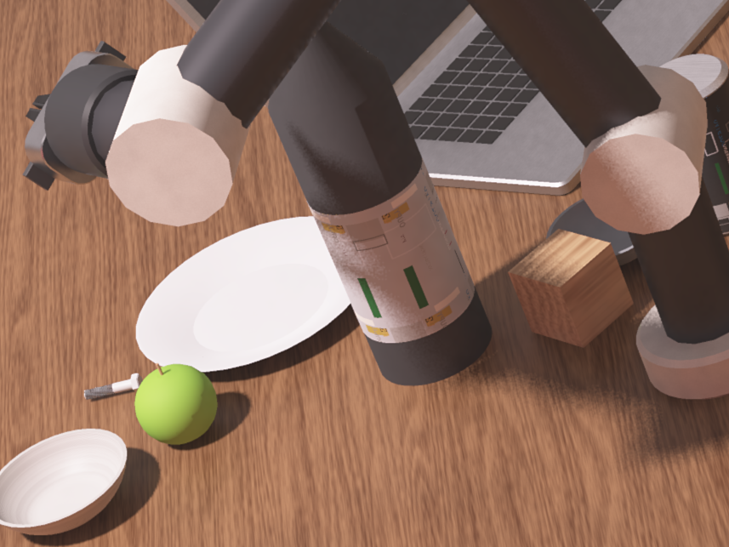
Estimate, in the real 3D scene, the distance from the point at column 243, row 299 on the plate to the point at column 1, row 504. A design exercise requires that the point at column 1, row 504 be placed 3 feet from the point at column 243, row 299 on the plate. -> 1 foot
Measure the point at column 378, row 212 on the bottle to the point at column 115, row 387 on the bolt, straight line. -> 1 foot
